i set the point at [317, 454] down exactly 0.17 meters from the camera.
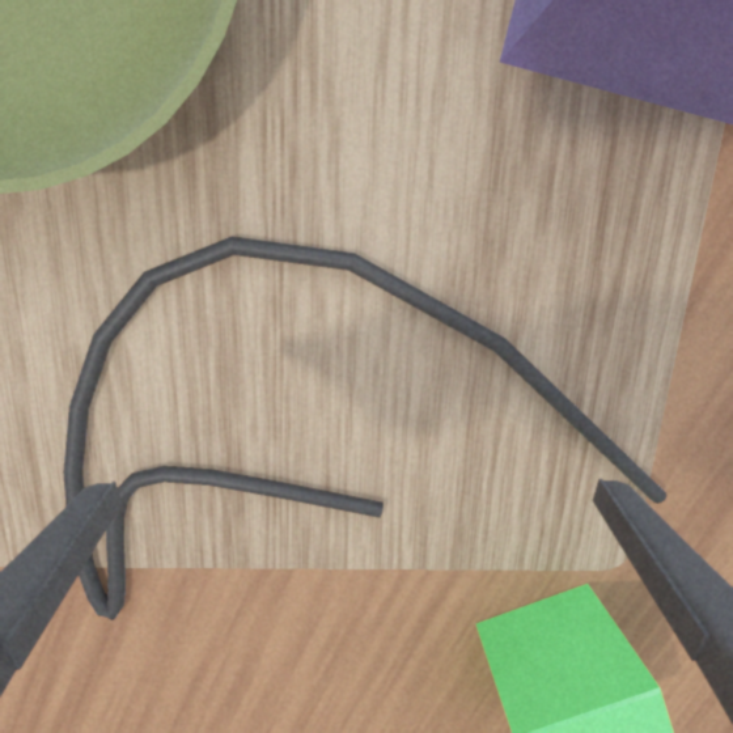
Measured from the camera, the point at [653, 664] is 0.201 meters away.
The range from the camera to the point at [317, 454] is 0.17 meters.
